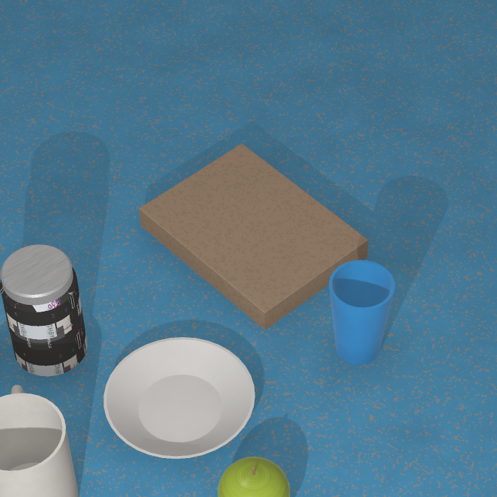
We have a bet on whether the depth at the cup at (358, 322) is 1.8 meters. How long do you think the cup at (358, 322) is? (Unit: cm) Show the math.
Depth ≈ 150.3 cm
Opposite edges: (362, 260), (362, 364)
Apparent size = 364 - 260 = 104 px
Focal length ≈ 1490 px
True size = depth × apparent size / focal length = 150.3 × 104 / 1490 = 10.5 cm
